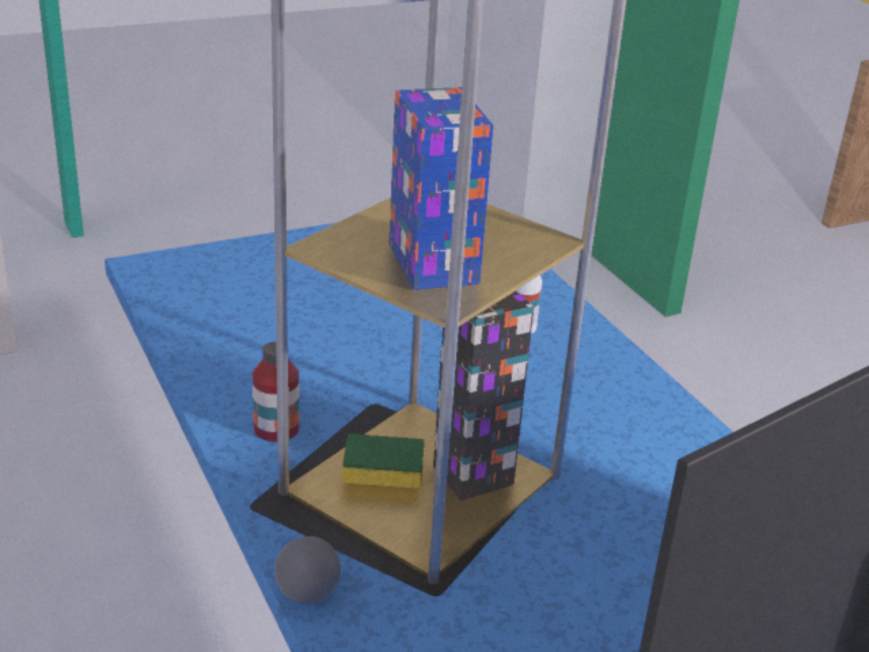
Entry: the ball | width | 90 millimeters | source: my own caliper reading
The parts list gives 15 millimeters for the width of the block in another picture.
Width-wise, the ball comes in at 90 millimeters.
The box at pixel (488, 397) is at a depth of 1813 millimeters.
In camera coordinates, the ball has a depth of 1644 millimeters.
